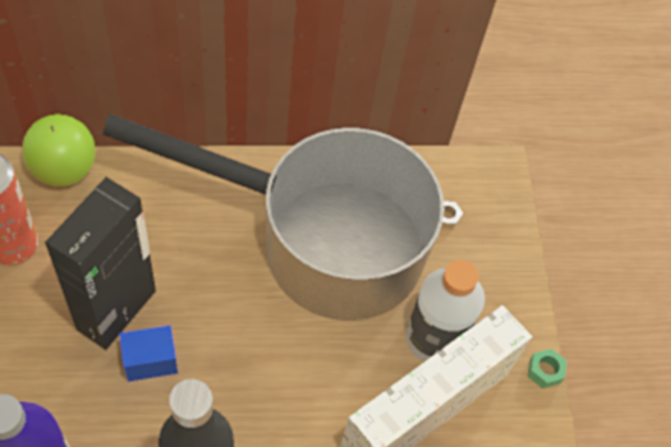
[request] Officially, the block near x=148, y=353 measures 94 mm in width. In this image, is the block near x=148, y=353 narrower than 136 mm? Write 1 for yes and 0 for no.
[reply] 1
